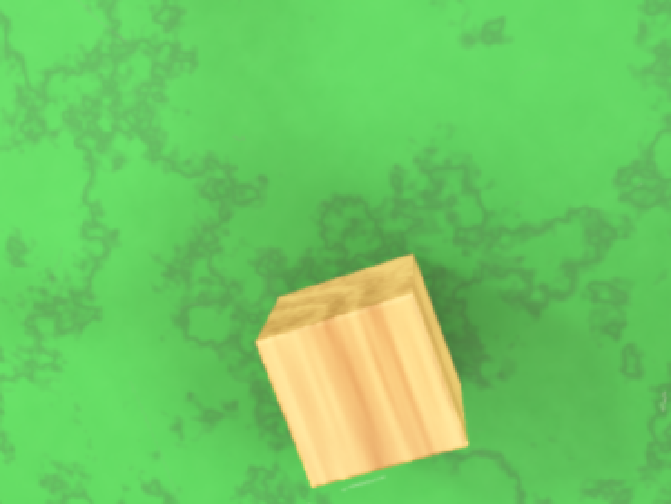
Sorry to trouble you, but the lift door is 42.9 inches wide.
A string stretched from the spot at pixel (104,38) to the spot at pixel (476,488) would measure 5.4 inches.
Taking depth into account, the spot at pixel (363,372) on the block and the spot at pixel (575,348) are 2.2 inches apart.
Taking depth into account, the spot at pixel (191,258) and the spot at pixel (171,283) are 0.3 inches apart.
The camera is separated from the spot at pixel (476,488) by 8.3 inches.
